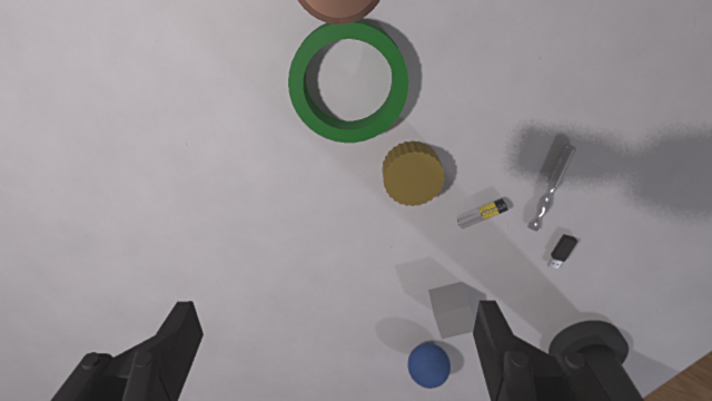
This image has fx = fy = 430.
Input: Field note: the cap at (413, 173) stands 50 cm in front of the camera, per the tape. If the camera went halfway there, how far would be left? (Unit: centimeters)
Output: 25
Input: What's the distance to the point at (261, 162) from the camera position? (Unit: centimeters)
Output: 52.9
